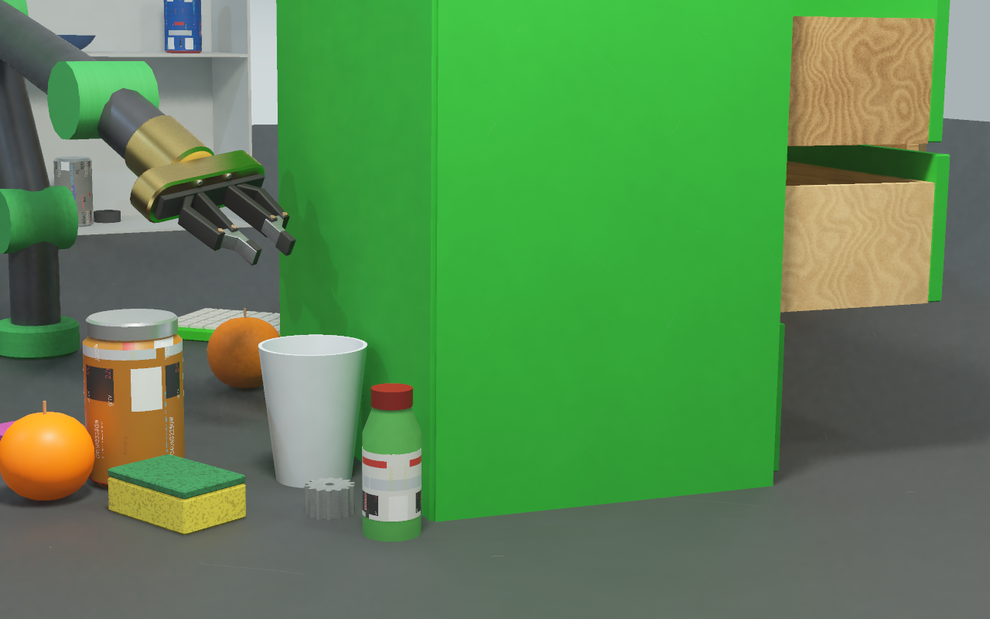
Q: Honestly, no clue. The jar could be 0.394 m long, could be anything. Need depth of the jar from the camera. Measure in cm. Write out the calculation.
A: True size ≈ 12.2 cm
Endpoints: (131, 308), (135, 461)
Apparent size = √((135 − 131)² + (461 − 308)²) = 153 px
Focal length ≈ 1600 px
Distance = focal length × true size / apparent size = 1600 × 12.2 / 153 = 127.6 cm
